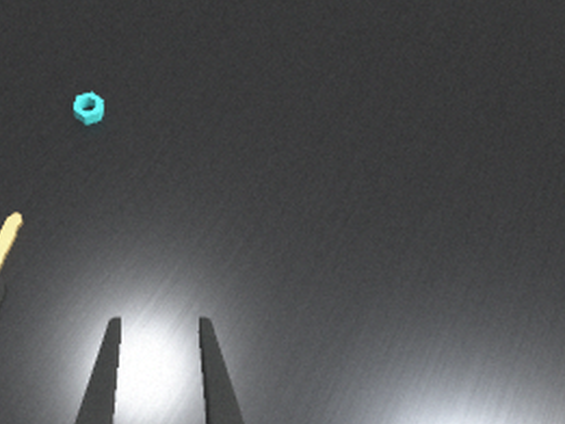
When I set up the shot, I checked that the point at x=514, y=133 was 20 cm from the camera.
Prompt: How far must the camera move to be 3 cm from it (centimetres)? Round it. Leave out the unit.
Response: 17

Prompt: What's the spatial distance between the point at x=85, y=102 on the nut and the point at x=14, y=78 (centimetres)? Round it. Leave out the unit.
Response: 3

